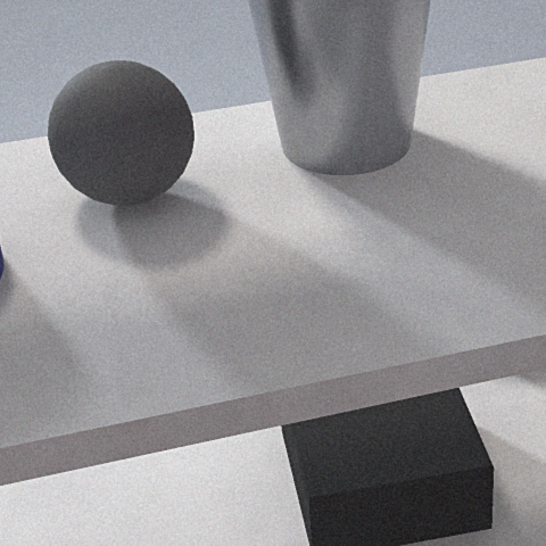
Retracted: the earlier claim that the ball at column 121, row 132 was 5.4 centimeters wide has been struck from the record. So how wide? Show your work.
Distance ~ 49.4 cm
Edges: (48, 133), (193, 133)
Span in the image = 193 - 48 = 145 px
Focal length ~ 1290 px
Actual span = distance * span in the image / focal length = 49.4 * 145 / 1290 = 5.6 cm
